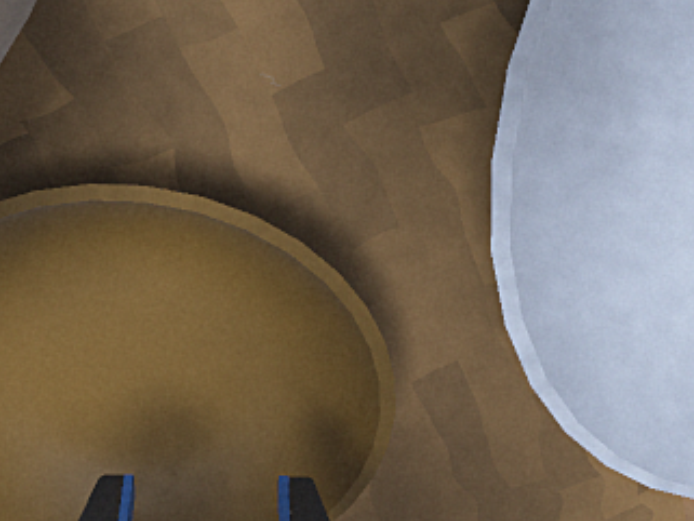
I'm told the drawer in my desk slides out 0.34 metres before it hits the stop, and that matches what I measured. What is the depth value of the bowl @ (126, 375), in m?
0.187
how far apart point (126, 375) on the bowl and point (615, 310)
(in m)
0.103
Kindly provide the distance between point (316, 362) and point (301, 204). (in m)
0.033
